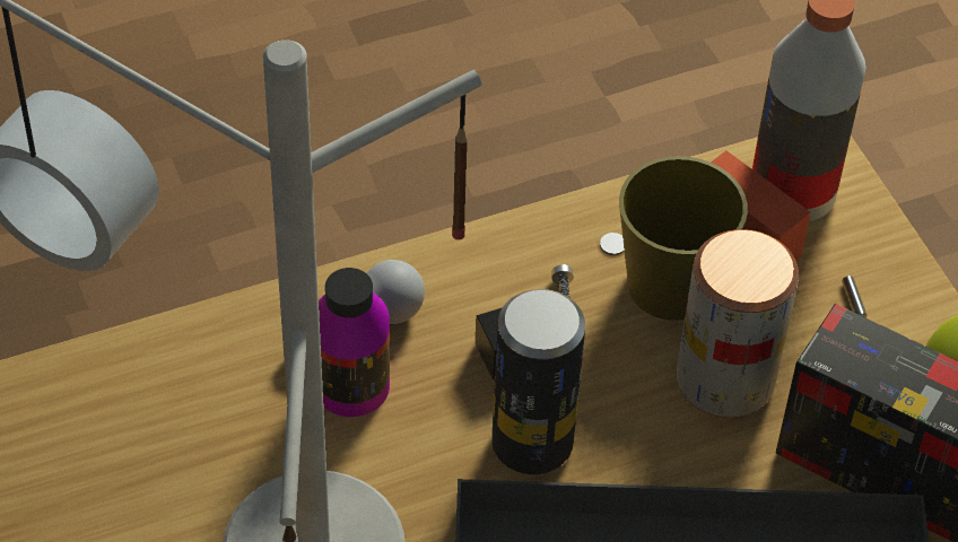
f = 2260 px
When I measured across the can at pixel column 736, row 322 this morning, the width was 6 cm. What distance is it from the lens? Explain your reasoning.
Real span ≈ 6.0 cm, as given
Endpoints: (686, 313), (786, 333)
Span in pixels = √((786 − 686)² + (333 − 313)²) = 102 px
Depth = focal length × real span / span in pixels = 2260 × 6.0 / 102 = 132.9 cm
